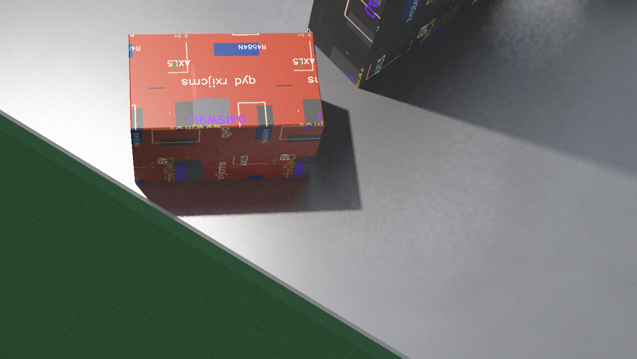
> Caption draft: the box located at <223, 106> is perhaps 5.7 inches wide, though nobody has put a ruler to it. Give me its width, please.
4.5 inches
